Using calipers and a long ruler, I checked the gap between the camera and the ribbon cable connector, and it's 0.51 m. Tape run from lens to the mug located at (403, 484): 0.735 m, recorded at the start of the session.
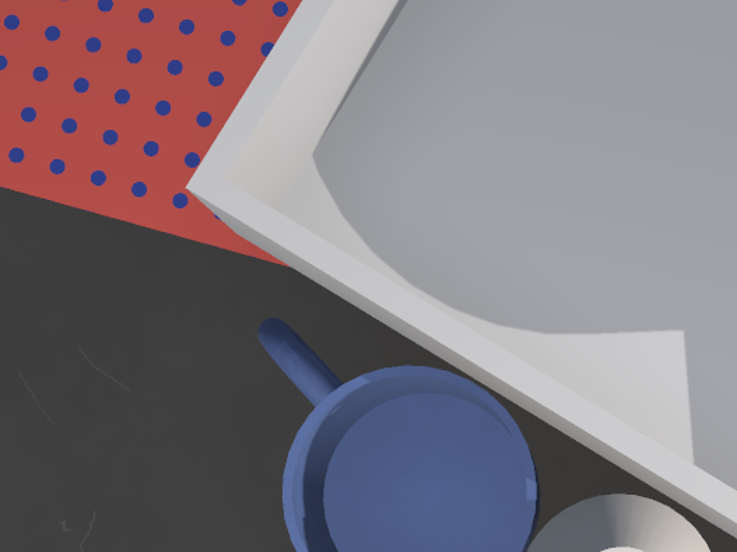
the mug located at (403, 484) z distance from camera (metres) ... 0.735
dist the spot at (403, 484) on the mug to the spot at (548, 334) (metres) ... 0.059
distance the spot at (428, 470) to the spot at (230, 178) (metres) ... 0.123
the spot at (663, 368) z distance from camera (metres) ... 0.732
